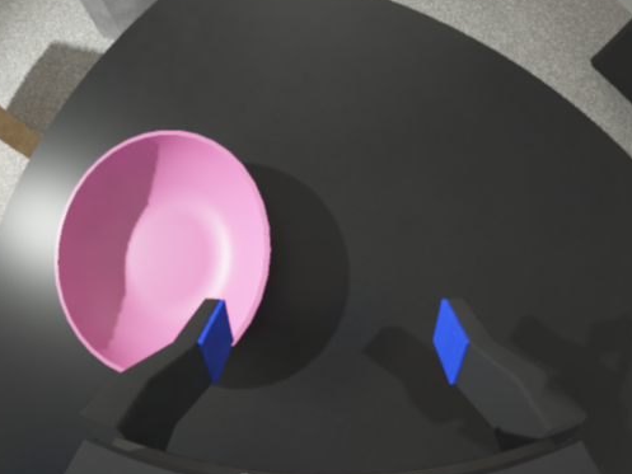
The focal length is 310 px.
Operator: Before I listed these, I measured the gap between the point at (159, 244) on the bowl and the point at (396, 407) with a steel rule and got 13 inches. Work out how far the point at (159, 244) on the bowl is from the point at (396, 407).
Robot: 13 inches
